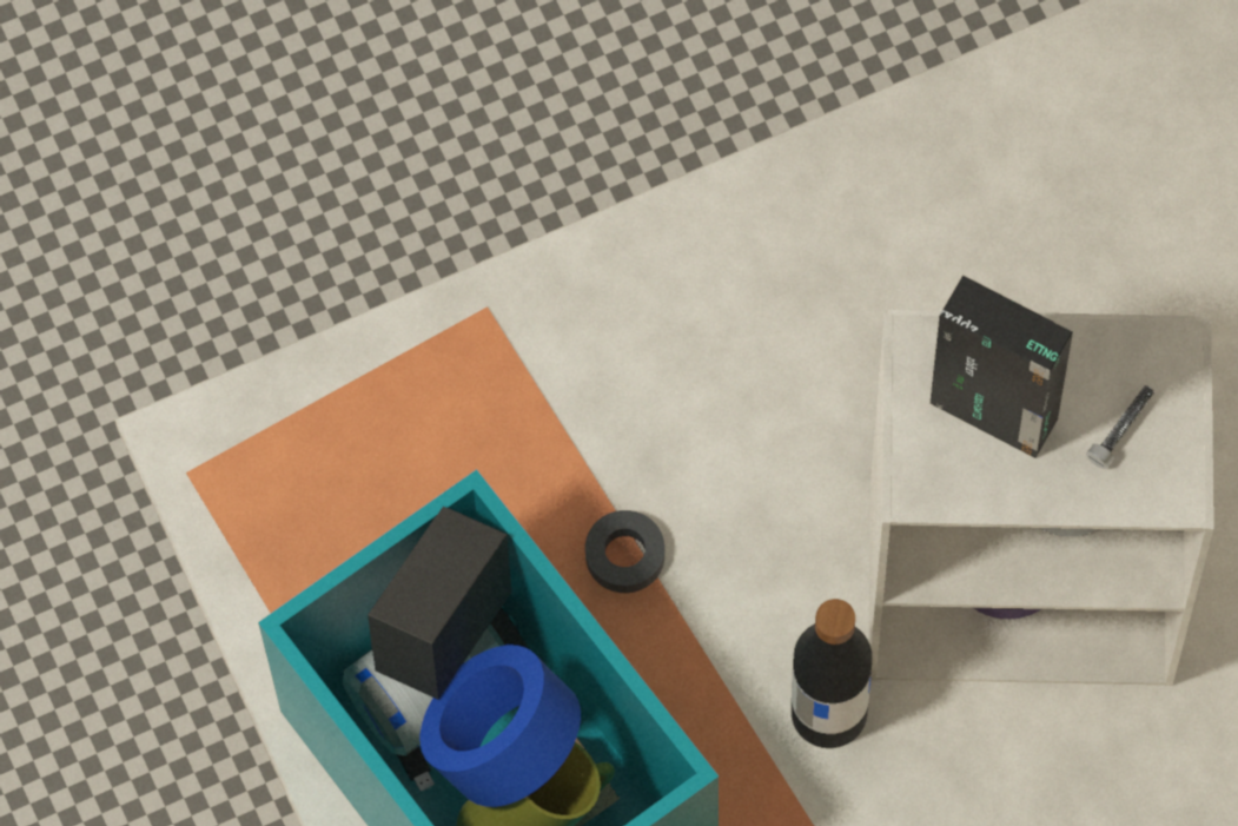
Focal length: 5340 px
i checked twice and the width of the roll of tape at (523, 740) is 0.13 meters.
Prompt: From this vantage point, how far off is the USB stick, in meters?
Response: 4.95 meters

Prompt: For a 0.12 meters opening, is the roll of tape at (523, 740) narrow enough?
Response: No

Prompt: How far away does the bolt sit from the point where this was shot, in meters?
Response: 4.61 meters

